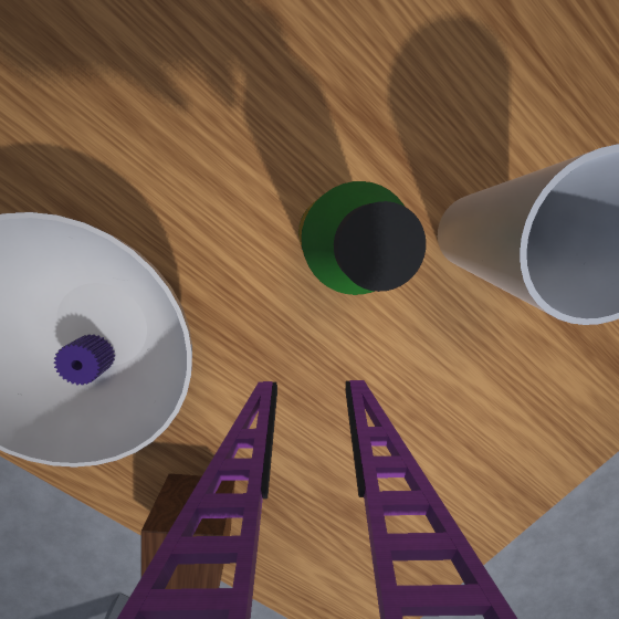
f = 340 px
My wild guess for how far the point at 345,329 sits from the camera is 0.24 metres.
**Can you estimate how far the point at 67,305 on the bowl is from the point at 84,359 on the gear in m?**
0.046

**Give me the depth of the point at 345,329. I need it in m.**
0.273

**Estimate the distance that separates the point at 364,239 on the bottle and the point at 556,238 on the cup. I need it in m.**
0.17

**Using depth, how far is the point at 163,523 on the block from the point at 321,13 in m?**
0.369

